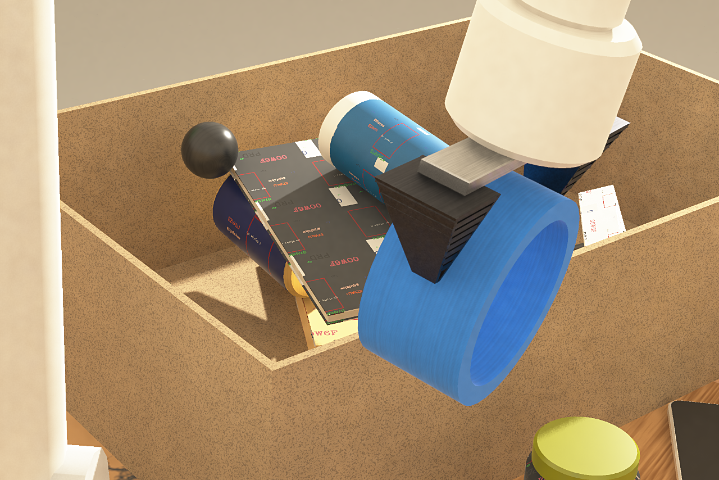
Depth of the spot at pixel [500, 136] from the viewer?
53.4 centimetres.
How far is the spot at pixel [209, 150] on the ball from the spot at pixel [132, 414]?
25.8 centimetres.
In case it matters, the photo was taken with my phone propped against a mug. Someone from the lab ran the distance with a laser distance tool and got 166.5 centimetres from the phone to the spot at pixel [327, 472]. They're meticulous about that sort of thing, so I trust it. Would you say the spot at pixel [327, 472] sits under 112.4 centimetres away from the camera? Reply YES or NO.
NO.
